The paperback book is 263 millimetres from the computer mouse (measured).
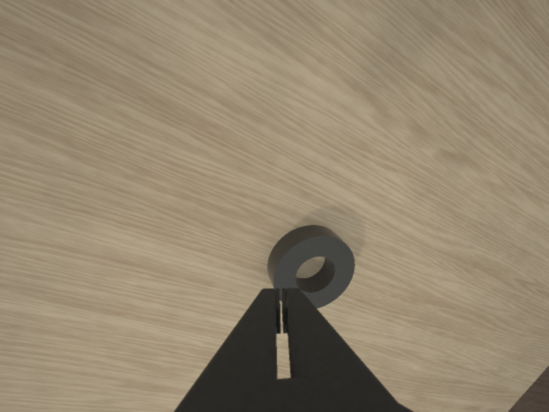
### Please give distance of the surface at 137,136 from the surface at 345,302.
217 millimetres.

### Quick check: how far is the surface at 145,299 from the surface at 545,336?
489 millimetres.

